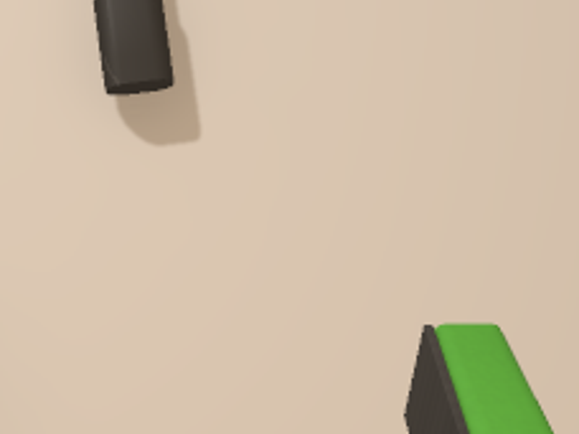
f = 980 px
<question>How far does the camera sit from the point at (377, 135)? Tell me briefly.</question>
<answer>Relative to the camera, the point at (377, 135) sits at a depth of 22.1 centimeters.</answer>
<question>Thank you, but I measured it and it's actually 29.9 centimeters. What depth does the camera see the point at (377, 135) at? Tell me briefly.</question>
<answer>Seen from the camera, the point at (377, 135) lies at a depth of 29.9 centimeters.</answer>
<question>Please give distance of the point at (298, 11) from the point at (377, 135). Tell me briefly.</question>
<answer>Going straight from the point at (298, 11) to the point at (377, 135) covers 4.5 centimeters.</answer>
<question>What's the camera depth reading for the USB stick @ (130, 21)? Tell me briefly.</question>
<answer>The USB stick @ (130, 21) sits 28.2 centimeters from the camera.</answer>
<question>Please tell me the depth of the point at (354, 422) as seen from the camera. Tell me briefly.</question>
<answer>Seen from the camera, the point at (354, 422) lies at a depth of 28.3 centimeters.</answer>
